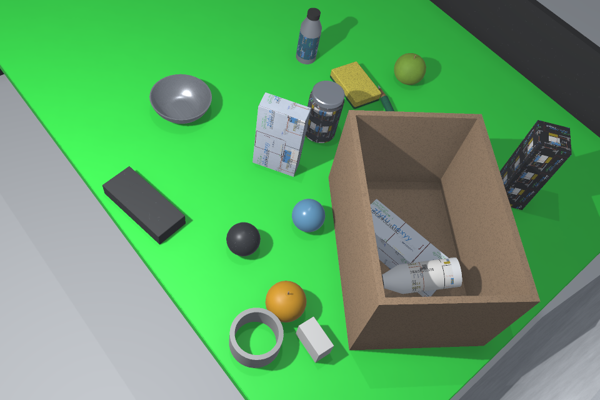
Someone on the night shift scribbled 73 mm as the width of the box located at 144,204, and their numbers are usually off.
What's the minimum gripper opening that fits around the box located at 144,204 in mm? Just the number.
72
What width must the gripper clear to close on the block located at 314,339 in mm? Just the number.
43
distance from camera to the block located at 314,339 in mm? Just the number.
990
